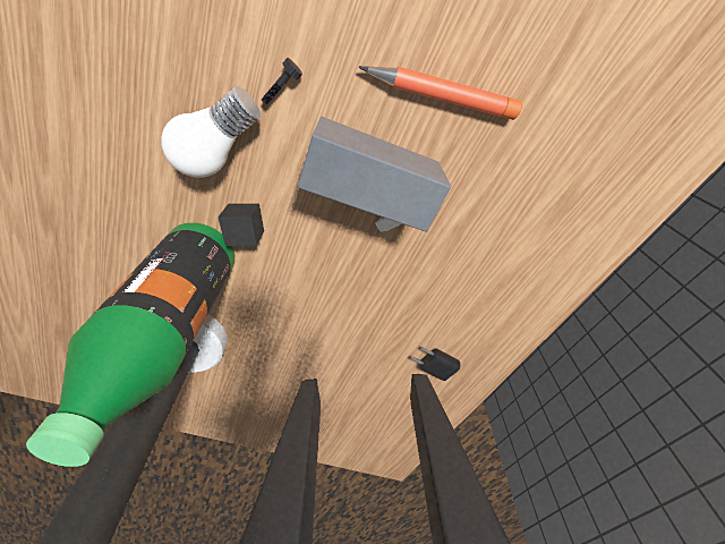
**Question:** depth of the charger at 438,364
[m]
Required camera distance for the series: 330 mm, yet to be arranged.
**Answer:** Around 0.416 m.

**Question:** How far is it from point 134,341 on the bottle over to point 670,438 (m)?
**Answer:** Around 0.633 m.

